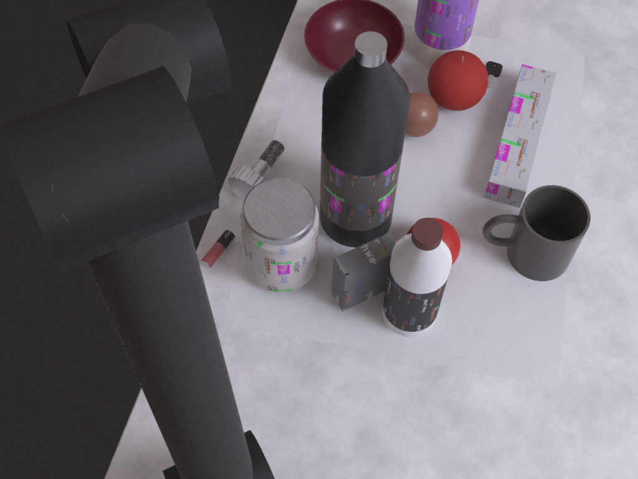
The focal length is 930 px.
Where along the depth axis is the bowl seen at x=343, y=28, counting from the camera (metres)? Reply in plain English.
1.266 m or so.
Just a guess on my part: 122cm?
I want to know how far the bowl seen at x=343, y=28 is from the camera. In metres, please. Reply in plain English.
Roughly 1.266 m from the viewpoint.
